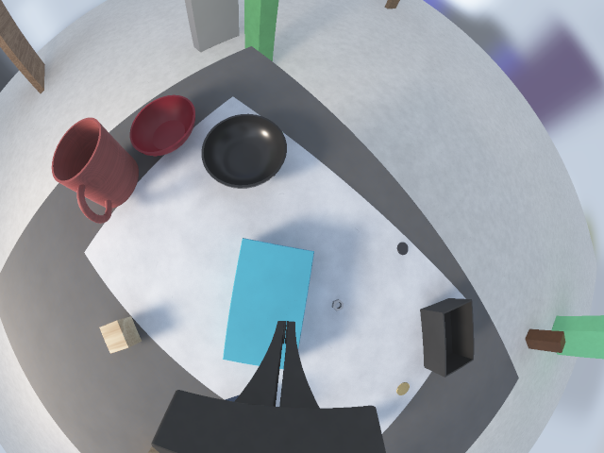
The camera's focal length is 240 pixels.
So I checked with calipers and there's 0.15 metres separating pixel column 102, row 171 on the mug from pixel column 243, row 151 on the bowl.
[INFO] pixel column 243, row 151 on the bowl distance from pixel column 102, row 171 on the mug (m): 0.15
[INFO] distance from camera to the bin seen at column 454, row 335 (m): 0.233
